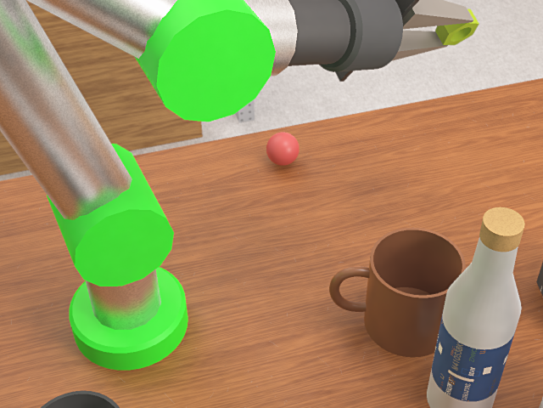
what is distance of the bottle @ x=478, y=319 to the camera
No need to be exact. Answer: 66 cm.
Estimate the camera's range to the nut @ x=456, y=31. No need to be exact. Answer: 77 cm.
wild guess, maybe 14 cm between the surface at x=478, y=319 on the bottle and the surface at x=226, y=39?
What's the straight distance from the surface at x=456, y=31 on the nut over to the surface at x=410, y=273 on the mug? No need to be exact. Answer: 25 cm.
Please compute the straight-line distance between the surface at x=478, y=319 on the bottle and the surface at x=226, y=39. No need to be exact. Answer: 30 cm.
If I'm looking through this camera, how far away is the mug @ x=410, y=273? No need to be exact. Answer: 86 cm.
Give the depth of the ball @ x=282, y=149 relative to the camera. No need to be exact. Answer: 99 cm.
